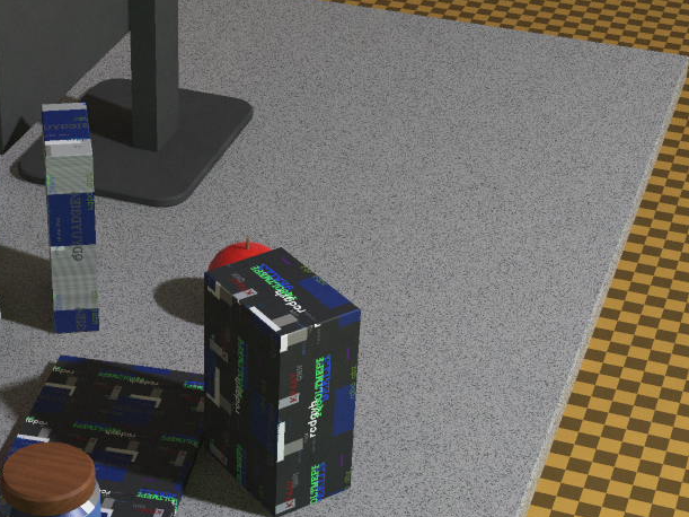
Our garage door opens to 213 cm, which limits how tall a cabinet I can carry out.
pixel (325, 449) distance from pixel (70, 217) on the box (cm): 29
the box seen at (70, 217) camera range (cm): 134
